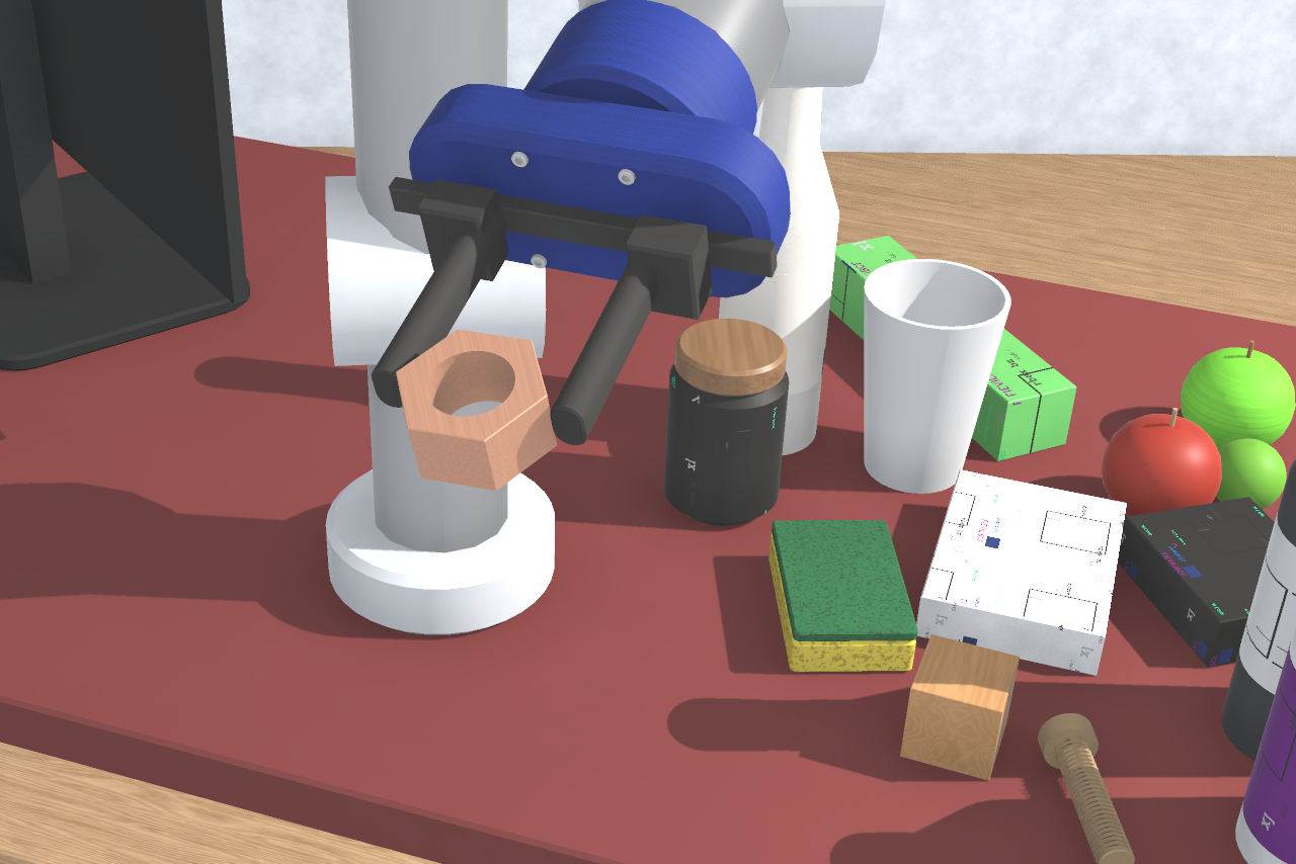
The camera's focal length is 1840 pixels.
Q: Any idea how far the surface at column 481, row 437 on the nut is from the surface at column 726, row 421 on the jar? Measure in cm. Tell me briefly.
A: Roughly 45 cm.
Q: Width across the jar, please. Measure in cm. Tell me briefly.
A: My estimate is 6 cm.
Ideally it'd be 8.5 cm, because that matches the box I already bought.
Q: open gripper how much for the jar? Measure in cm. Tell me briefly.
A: Roughly 6 cm.
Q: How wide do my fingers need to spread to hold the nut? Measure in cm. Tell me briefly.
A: Just about 3.8 cm.
